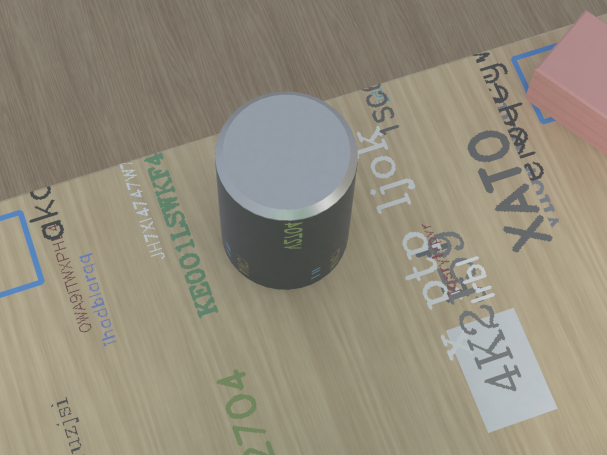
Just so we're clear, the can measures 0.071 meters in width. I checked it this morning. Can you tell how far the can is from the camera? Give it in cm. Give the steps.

True span = 7.1 cm, as given
Edges: (217, 190), (353, 190)
Span in the image = 353 - 217 = 136 px
Focal length ≈ 1490 px
Distance from the camera = focal length * true span / span in the image = 1490 * 7.1 / 136 = 77.8 cm
